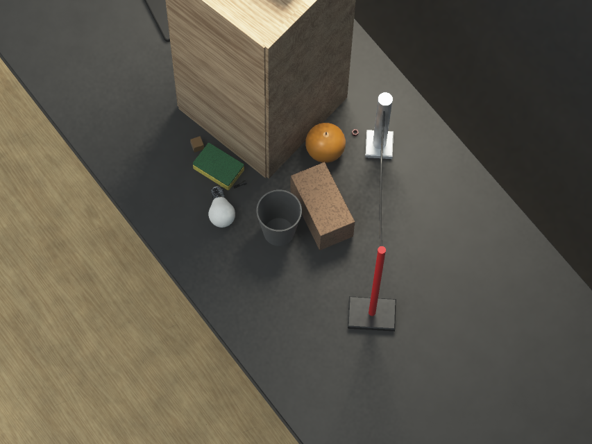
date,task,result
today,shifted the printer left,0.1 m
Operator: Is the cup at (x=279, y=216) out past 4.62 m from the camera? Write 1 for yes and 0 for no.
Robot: 0
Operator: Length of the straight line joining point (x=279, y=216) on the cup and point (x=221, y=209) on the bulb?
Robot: About 0.13 m
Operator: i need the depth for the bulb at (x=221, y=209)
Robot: About 3.49 m
